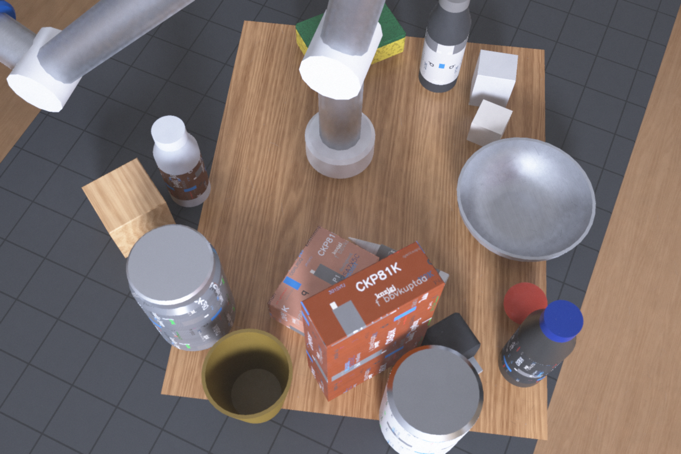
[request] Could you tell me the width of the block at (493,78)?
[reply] 4.3 cm
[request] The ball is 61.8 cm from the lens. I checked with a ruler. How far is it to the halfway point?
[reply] 30.9 cm
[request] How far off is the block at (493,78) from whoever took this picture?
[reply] 70.3 cm
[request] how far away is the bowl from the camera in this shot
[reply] 69.7 cm
